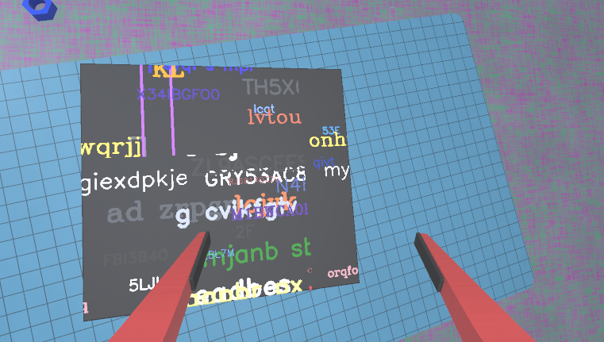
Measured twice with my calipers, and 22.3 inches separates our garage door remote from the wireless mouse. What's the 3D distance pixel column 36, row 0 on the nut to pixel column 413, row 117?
14.3 inches
